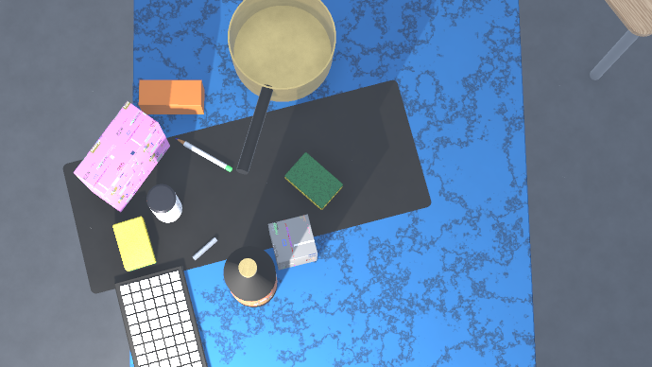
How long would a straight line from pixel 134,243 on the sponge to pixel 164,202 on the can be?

13 cm

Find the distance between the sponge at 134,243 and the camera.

242 cm

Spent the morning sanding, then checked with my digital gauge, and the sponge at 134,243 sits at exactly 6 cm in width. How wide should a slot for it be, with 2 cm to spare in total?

8 cm

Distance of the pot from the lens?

264 cm

